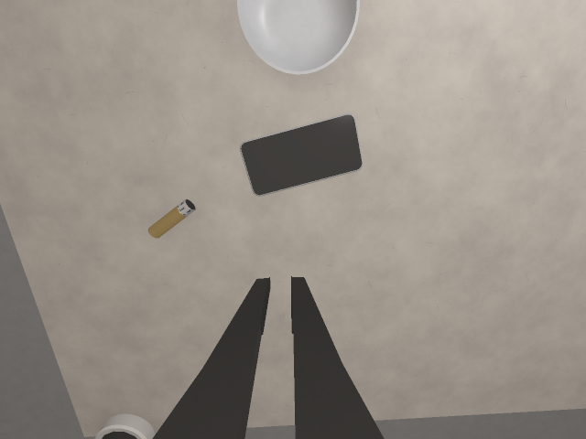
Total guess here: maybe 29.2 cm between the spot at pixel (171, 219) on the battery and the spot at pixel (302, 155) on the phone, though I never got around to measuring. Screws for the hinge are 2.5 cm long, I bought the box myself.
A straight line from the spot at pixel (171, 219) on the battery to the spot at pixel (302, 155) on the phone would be 18.7 cm long.
